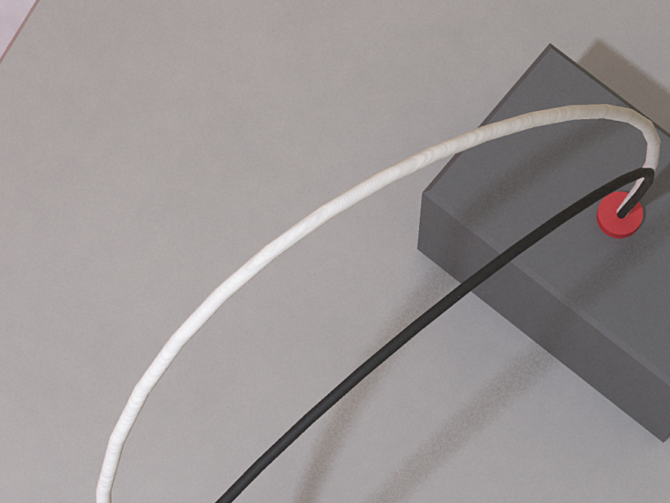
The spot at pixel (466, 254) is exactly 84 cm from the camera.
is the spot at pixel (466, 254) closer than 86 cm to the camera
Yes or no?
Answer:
Yes
